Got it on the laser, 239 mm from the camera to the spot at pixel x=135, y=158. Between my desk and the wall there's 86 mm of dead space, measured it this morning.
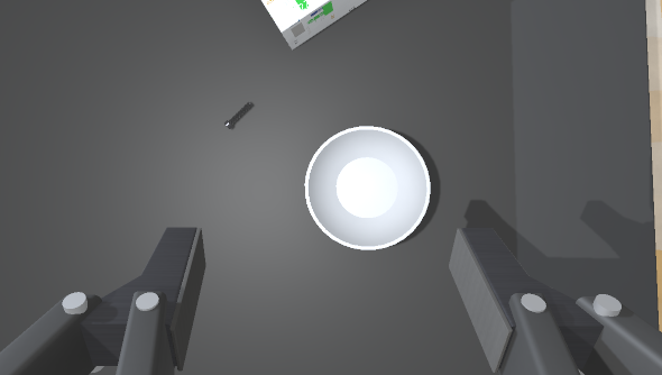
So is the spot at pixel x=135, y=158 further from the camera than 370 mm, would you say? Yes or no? No.
